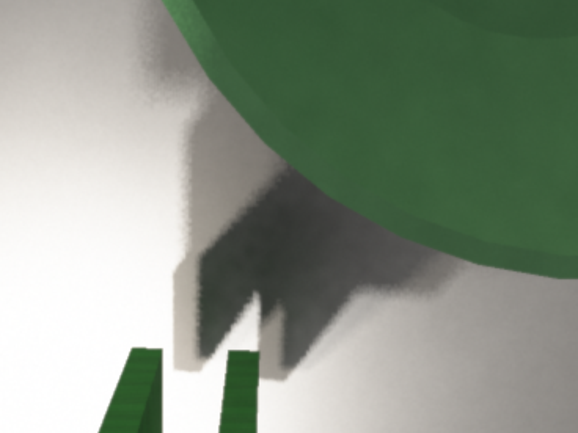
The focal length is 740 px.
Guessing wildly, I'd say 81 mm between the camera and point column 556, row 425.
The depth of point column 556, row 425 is 133 mm.
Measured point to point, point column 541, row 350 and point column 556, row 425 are 15 mm apart.
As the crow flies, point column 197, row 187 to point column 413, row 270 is 39 mm.
